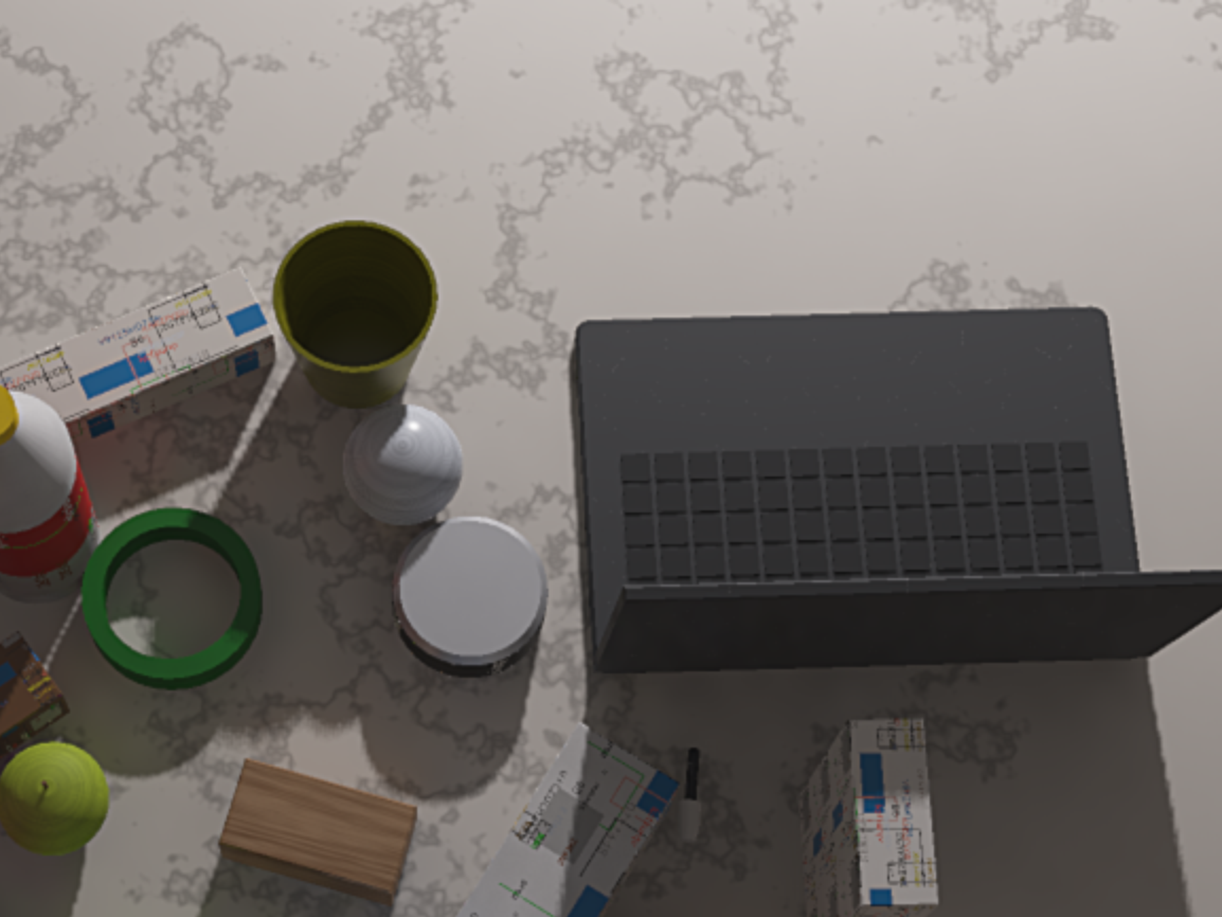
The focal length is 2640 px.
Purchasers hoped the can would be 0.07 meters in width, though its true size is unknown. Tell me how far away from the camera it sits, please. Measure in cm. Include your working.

Actual span ≈ 8.4 cm
Opposite edges: (392, 597), (547, 597)
Apparent span = 547 - 392 = 155 px
Depth = focal length * actual span / apparent span = 2640 * 8.4 / 155 = 143.1 cm
